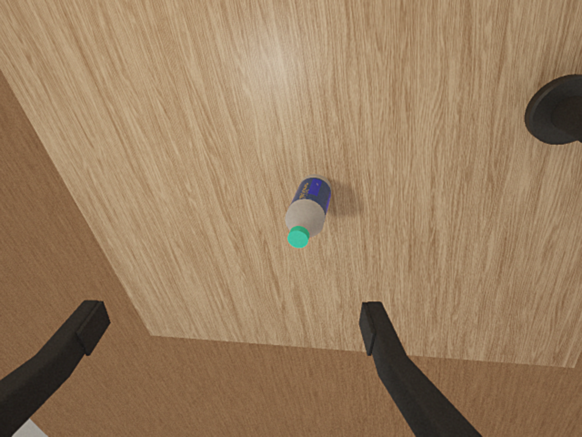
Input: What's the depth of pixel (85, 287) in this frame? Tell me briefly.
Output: Roughly 2410 millimetres.
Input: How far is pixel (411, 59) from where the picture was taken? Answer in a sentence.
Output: It's roughly 449 millimetres from the lens.
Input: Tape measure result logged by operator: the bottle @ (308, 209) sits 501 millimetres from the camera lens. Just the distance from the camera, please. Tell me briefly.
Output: Depth: 501 millimetres.
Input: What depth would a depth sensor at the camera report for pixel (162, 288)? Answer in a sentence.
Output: The depth is 885 millimetres.
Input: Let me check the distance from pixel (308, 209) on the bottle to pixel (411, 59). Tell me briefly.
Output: Straight line: 273 millimetres.
